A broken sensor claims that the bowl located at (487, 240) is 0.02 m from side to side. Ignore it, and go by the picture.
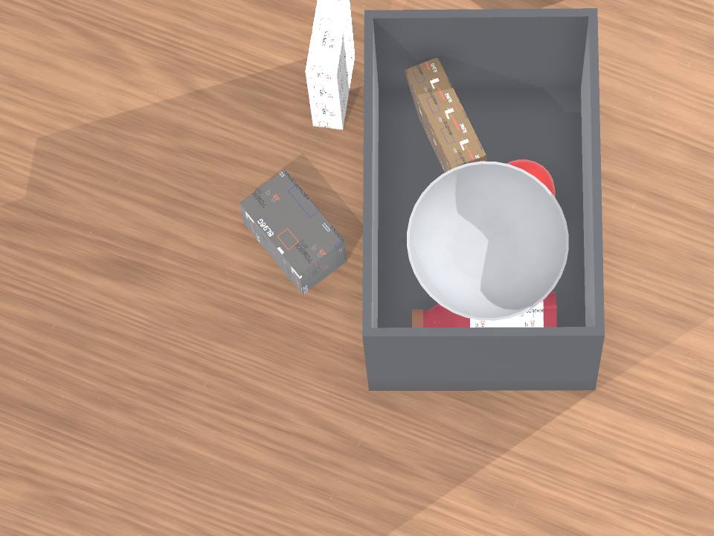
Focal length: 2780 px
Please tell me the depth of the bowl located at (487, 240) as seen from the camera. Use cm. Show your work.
Physical span ≈ 17.7 cm
Edge pixels: (407, 241), (568, 241)
Apparent span = 568 - 407 = 161 px
Depth = focal length × physical span / apparent span = 2780 × 17.7 / 161 = 305.6 cm
